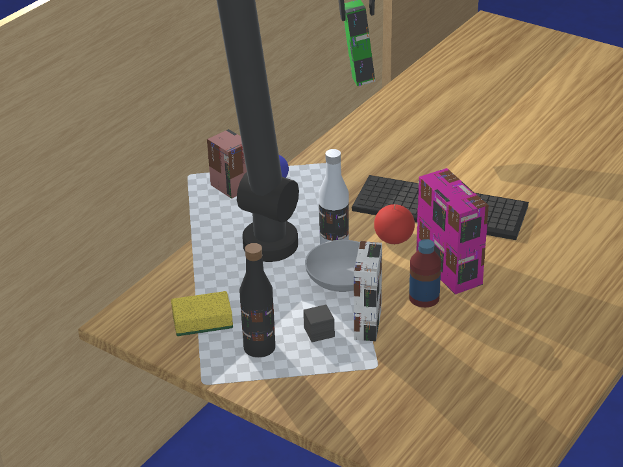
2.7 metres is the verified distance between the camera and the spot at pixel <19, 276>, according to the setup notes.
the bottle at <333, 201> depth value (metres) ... 2.5
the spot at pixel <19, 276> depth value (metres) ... 2.7
